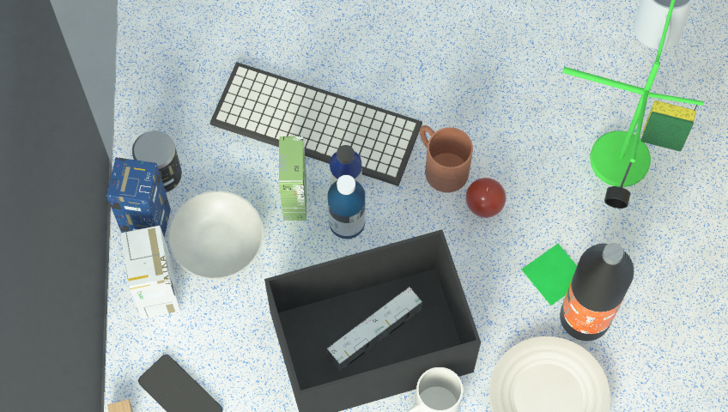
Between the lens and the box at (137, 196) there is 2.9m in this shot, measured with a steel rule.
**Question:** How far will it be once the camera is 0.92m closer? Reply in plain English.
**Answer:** That comes to 1.98m.

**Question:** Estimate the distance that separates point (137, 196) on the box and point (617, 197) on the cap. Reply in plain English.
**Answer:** The distance from point (137, 196) on the box to point (617, 197) on the cap is 0.92m.

